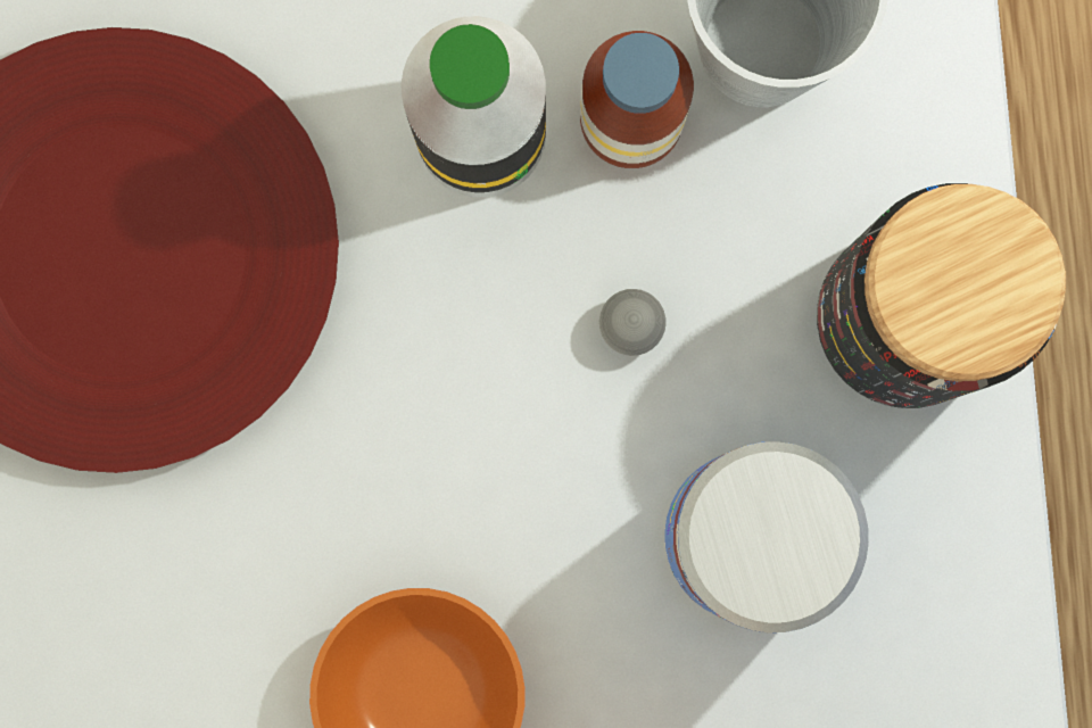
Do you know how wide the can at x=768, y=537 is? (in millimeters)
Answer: 81mm
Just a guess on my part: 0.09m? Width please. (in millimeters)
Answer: 81mm
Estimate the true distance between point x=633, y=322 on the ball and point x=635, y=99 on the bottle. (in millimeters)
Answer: 110mm
